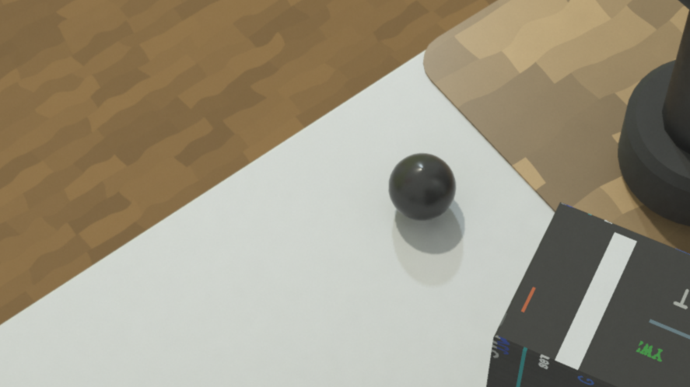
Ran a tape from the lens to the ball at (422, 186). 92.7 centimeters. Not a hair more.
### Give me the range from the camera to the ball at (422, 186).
It's 92.7 centimeters away.

